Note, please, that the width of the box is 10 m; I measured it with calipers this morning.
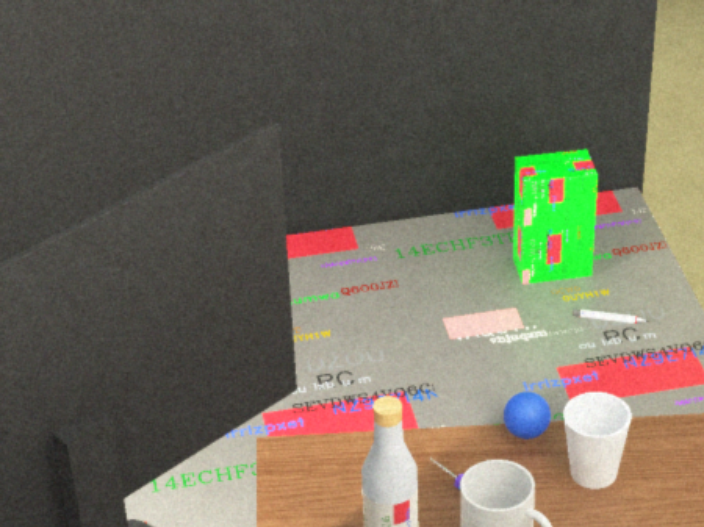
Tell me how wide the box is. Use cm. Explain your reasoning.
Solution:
10 m can't be right, so I'll go by the picture.
Depth ~ 253.5 cm
Edges: (515, 217), (595, 217)
Apparent size = 595 - 515 = 80 px
Focal length ~ 1960 px
Real size = depth * apparent size / focal length = 253.5 * 80 / 1960 = 10.3 cm
